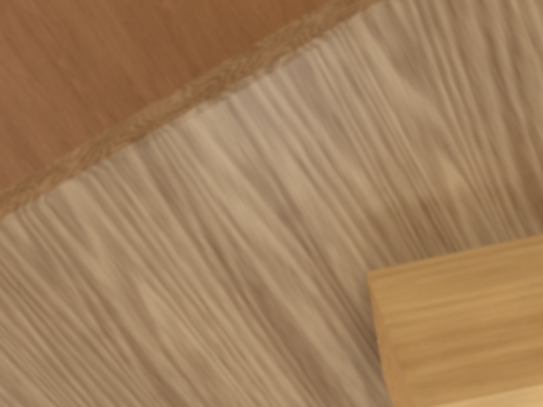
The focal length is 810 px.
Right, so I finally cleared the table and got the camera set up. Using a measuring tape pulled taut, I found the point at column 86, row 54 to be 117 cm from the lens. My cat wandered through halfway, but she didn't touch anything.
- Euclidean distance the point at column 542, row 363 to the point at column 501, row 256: 6.1 cm.
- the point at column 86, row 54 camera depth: 117 cm.
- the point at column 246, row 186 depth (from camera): 29.8 cm.
